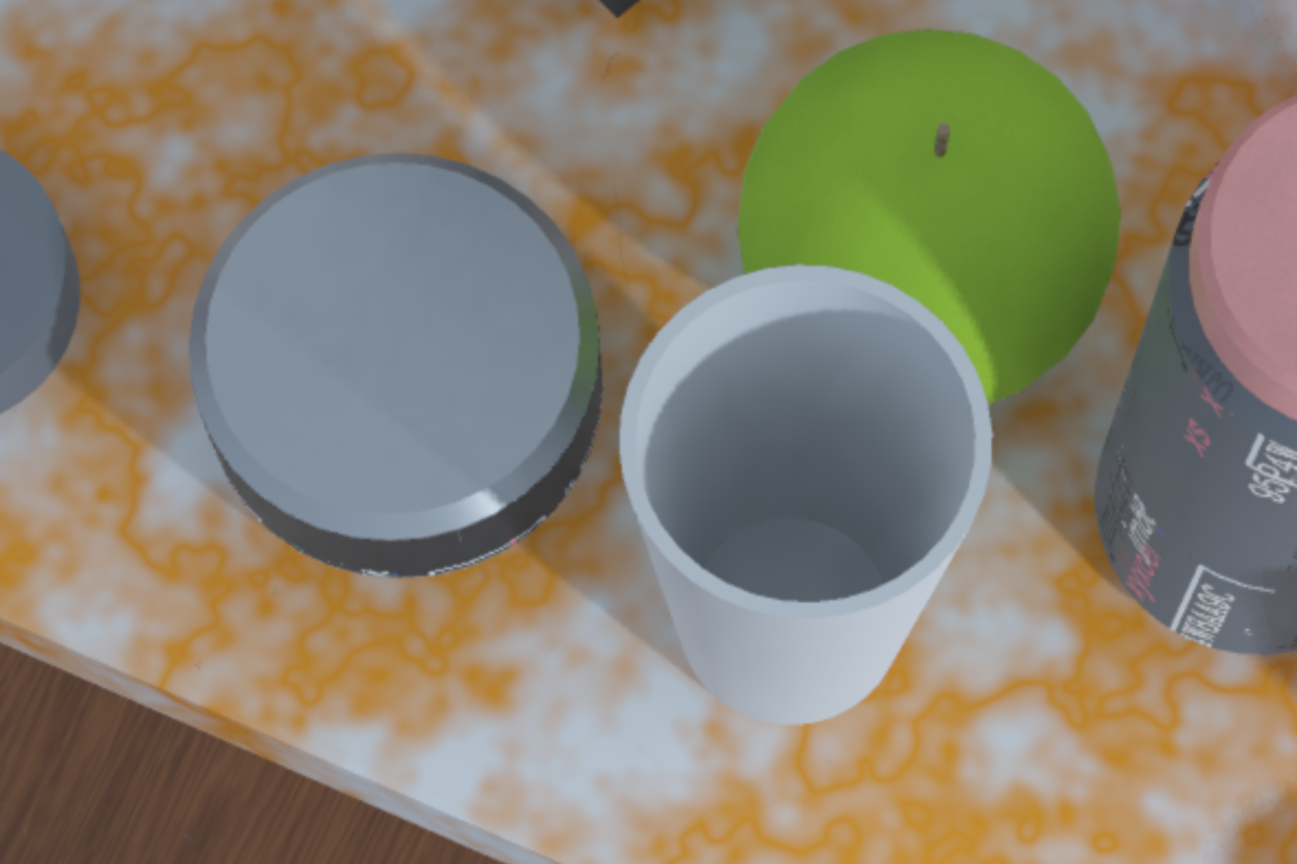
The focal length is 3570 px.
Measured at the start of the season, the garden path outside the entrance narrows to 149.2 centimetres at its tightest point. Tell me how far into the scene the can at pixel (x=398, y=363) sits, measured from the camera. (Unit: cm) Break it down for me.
True size ≈ 8.4 cm
Edge pixels: (191, 381), (599, 350)
Apparent size = √((599 - 191)² + (381 - 350)²) = 409 px
Depth = focal length · true size / apparent size = 3570 · 8.4 / 409 = 73.3 cm
